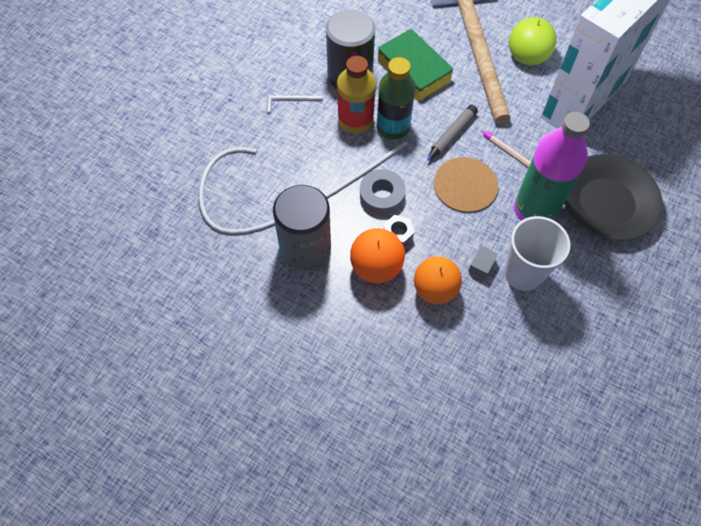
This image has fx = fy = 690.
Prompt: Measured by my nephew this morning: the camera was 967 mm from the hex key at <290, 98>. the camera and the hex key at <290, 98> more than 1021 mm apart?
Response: No

